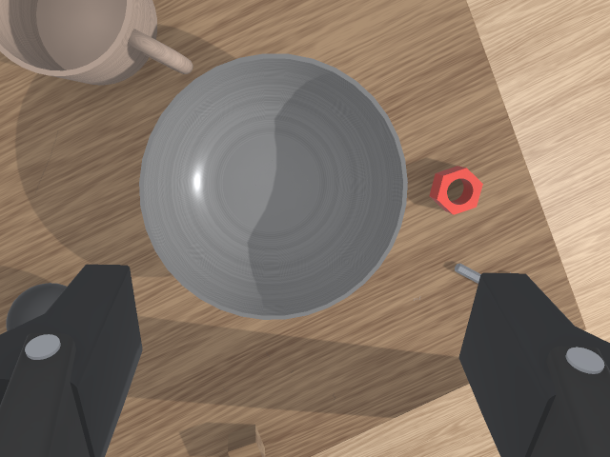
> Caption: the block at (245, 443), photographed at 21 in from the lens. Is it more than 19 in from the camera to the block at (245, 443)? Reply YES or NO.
YES.
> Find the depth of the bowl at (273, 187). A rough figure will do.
20 in.
